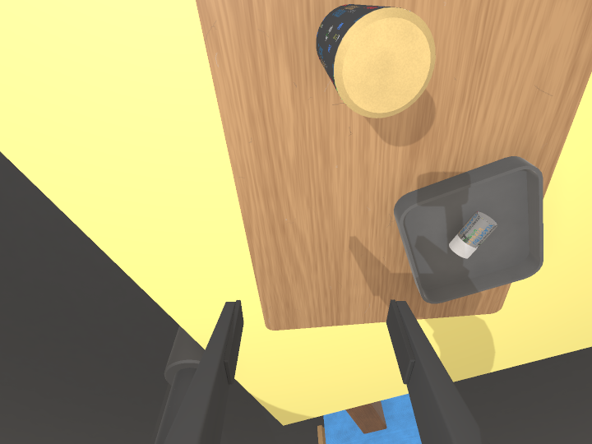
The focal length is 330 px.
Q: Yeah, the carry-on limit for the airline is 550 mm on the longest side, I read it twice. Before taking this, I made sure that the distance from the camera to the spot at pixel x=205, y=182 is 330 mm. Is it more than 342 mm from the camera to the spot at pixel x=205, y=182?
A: No.
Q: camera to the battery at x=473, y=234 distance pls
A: About 344 mm.
